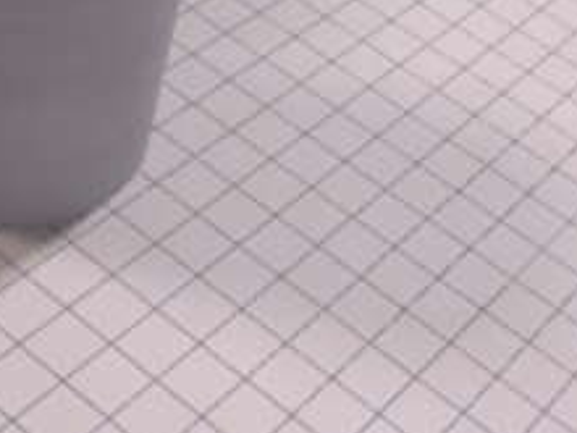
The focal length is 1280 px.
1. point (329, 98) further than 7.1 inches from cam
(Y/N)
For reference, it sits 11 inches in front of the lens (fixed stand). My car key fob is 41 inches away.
Y.
